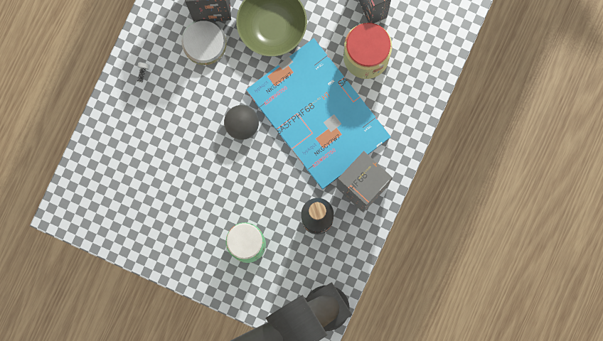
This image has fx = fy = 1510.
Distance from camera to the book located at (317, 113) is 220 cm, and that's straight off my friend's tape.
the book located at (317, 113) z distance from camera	220 cm
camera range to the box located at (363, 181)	206 cm
